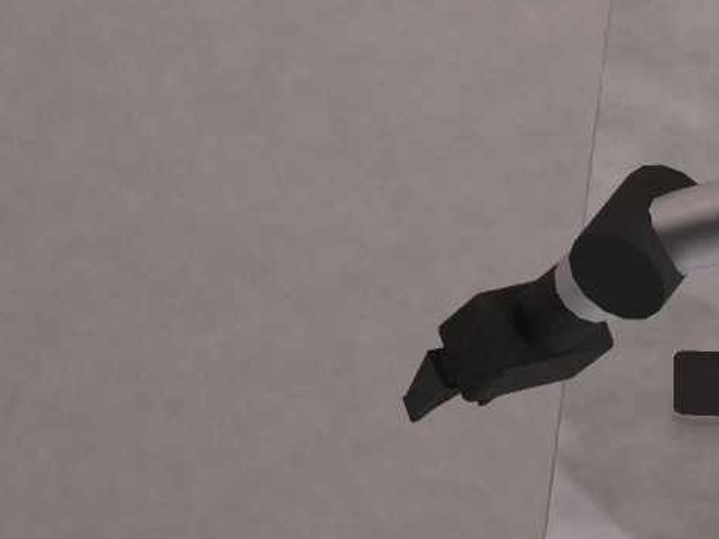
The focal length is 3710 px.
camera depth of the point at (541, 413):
12.7 ft.
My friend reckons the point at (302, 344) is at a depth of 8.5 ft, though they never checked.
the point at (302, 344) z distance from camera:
13 ft.
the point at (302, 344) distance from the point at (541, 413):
0.9 ft.
